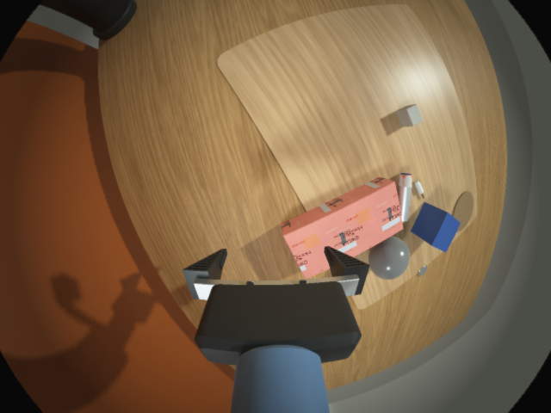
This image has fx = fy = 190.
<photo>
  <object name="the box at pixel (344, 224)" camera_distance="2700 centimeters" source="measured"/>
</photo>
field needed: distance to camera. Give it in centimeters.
Roughly 22 centimeters. The 2700 centimeters figure must have the wrong number or unit.
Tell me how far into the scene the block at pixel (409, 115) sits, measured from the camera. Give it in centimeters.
about 19.5 centimeters
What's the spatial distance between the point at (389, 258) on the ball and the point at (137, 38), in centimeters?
about 49.1 centimeters
